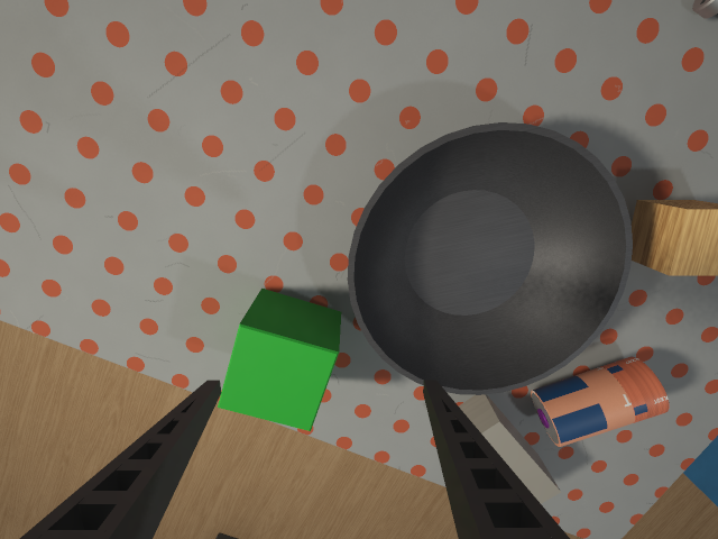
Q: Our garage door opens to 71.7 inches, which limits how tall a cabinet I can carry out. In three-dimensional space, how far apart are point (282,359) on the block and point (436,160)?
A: 4.6 inches
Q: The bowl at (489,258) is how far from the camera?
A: 8.2 inches
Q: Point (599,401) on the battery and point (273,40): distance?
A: 9.9 inches
